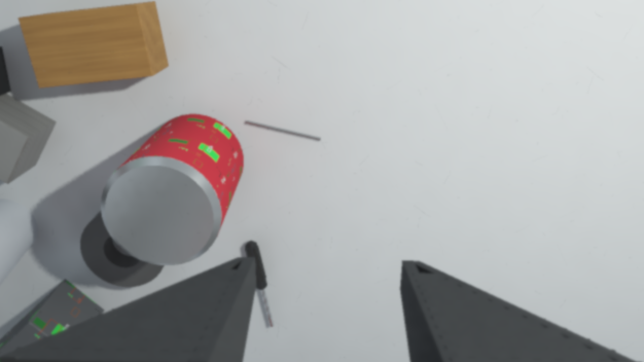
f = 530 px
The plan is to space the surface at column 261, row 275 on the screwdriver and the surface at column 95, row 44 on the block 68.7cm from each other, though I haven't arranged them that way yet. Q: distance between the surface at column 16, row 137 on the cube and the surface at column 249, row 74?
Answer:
17cm.
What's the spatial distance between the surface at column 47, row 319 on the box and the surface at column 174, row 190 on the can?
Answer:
19.9cm.
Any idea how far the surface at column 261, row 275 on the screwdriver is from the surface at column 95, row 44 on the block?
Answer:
22.2cm.
